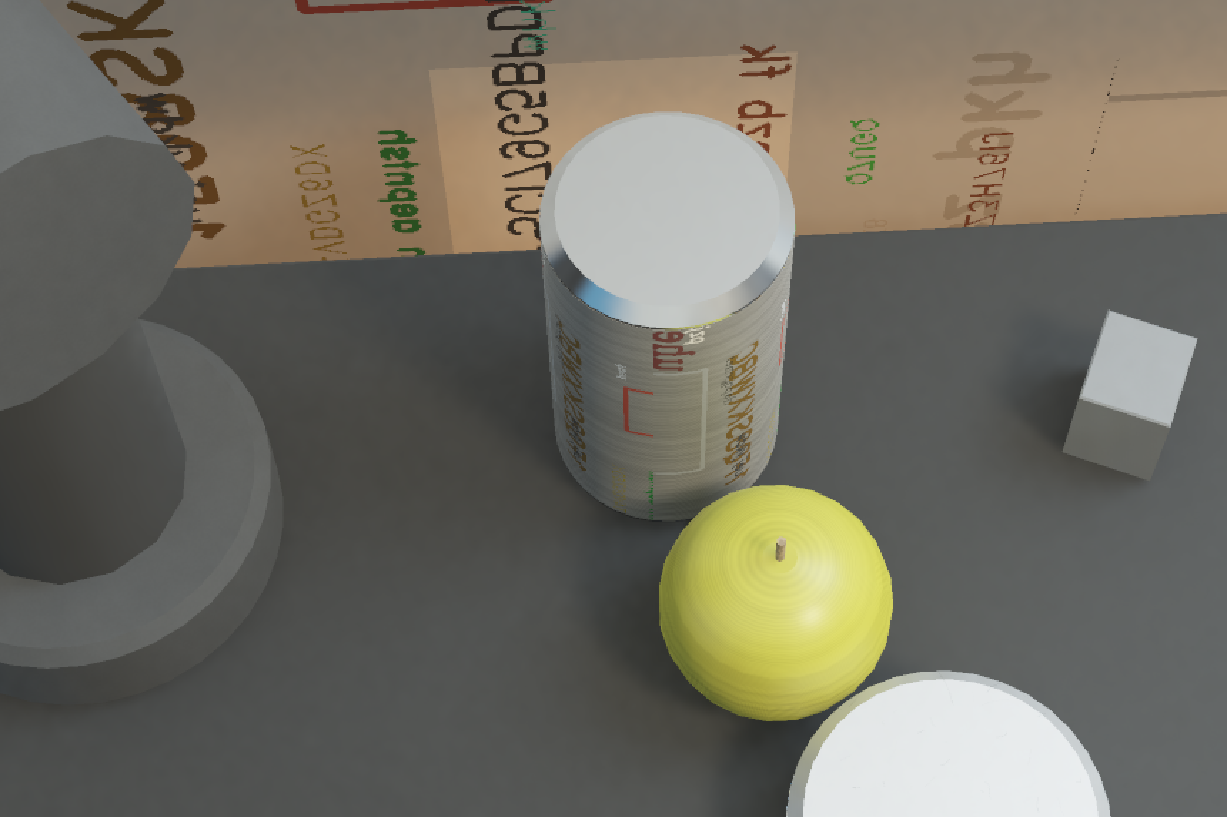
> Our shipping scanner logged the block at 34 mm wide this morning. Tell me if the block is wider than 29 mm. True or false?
true
